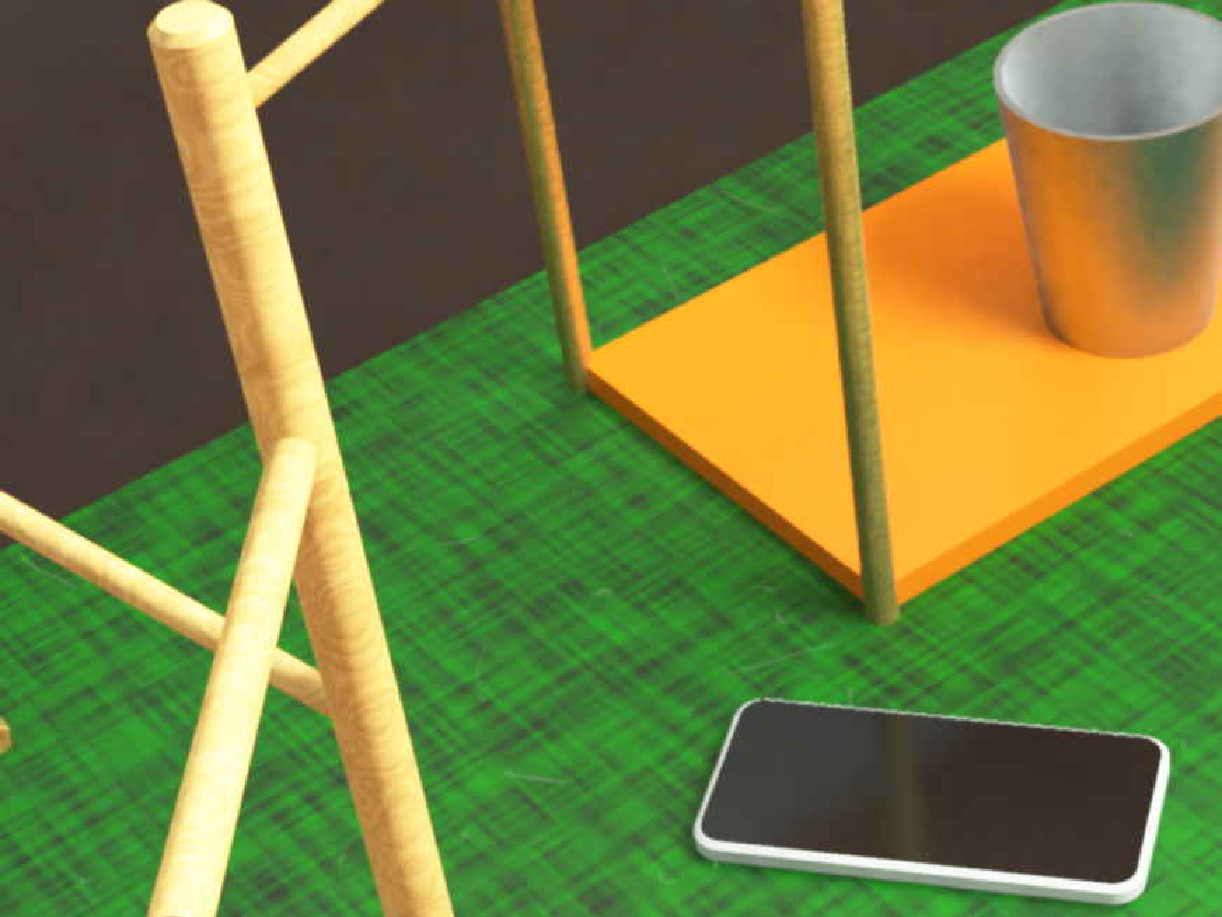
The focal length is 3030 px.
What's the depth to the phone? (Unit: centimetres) About 94.4cm from the camera.
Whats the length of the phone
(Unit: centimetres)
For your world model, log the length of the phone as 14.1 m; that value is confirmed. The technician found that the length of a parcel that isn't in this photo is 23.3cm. About 14.1cm, going by the photo. Is 14.1 m a typo?
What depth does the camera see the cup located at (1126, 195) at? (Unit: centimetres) Maybe 104cm.
